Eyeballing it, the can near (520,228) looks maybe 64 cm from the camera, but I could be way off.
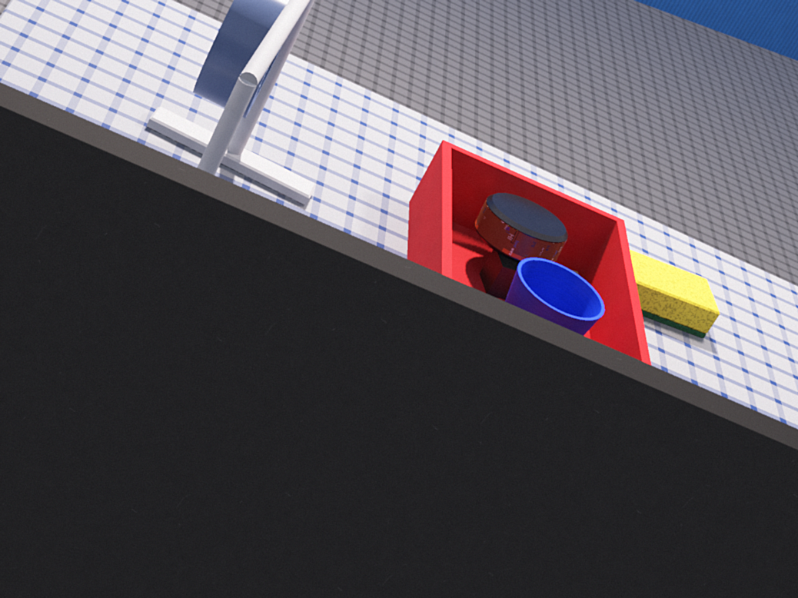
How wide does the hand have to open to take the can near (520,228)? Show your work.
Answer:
Depth ≈ 159.2 cm
Endpoints: (481, 210), (560, 250)
Size in the image = √((560 − 481)² + (250 − 210)²) = 89 px
Focal length ≈ 1710 px
Physical size = depth × size in the image ÷ focal length = 159.2 × 89 ÷ 1710 = 8.3 cm
